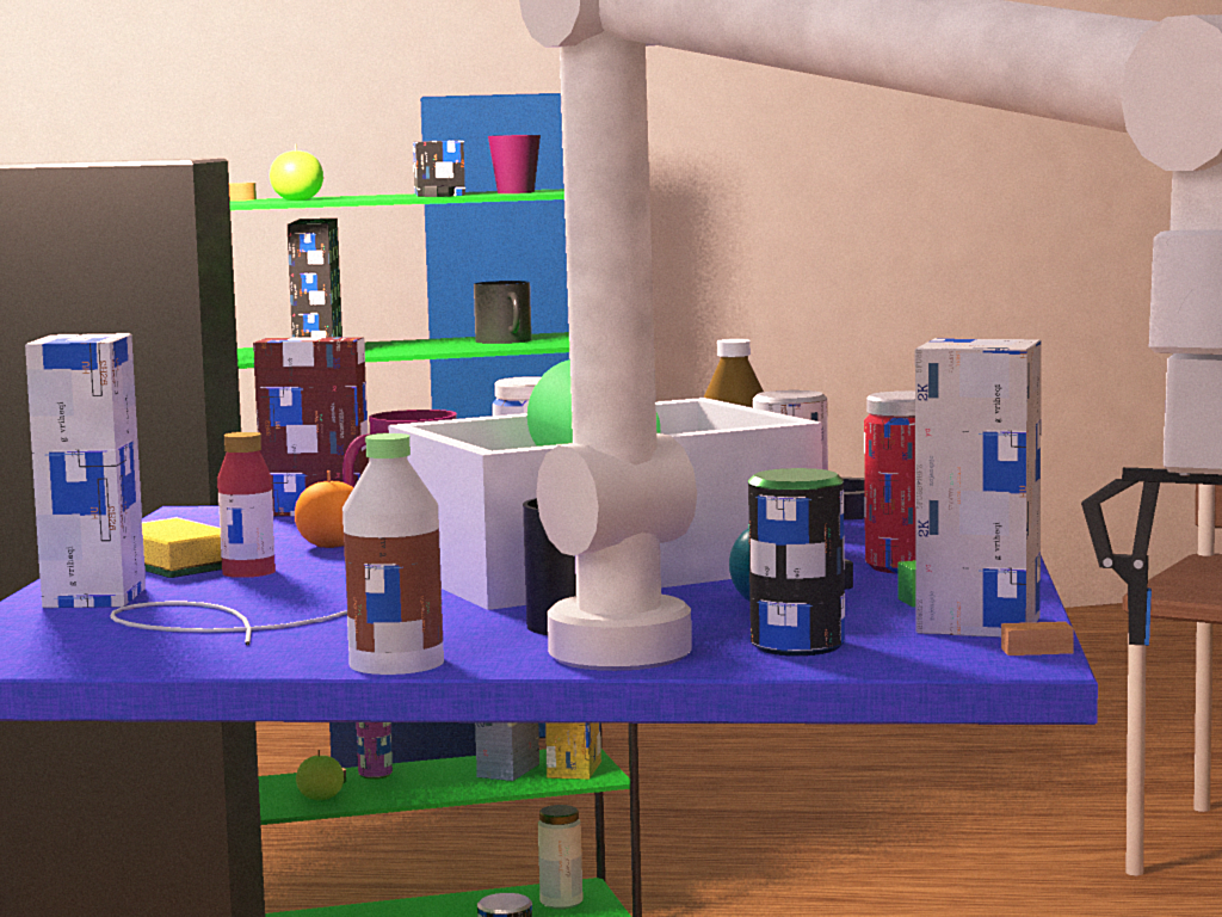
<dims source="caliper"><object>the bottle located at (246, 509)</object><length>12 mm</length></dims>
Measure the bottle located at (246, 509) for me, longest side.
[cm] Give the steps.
12 mm can't be right, so I'll go by the picture.
Distance from the camera ~ 187.8 cm
Opposite edges: (242, 432), (249, 576)
Span in pixels = sqrt((249 - 242)**2 + (576 - 432)**2) = 144 px
Focal length ~ 2270 px
True span = distance from the camera * span in pixels / focal length = 187.8 * 144 / 2270 = 11.9 cm
